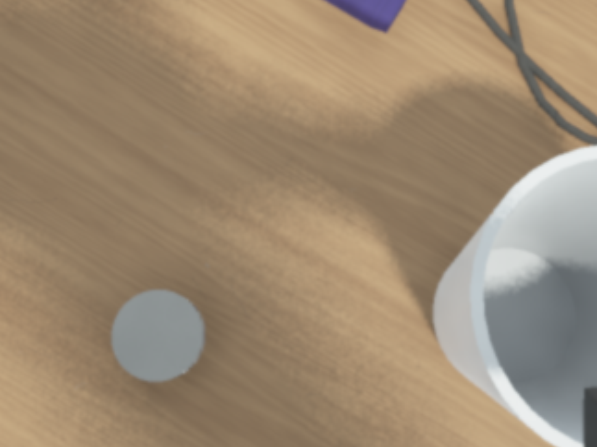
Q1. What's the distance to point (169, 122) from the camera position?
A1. 30.2 cm

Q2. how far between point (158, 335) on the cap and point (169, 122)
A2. 7.6 cm

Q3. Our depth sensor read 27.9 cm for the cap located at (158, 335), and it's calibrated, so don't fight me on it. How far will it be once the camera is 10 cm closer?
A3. 17.9 cm

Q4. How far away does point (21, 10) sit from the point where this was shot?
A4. 30.6 cm

